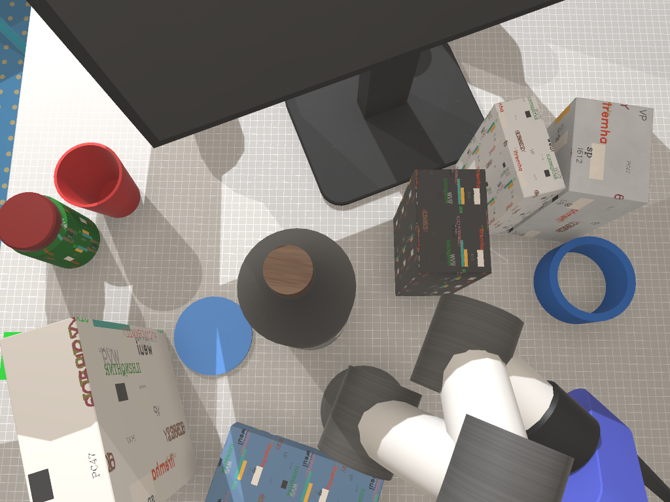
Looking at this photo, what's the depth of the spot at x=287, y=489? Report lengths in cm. The z-distance from the camera to the spot at x=287, y=489 is 56 cm.
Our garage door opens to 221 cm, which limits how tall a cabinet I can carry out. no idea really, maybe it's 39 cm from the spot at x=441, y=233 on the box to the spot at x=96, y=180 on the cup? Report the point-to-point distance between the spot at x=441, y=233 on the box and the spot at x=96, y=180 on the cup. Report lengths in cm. Measured point to point, the spot at x=441, y=233 on the box and the spot at x=96, y=180 on the cup are 41 cm apart.
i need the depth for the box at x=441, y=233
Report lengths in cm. Measured from the camera, the box at x=441, y=233 is 47 cm away.
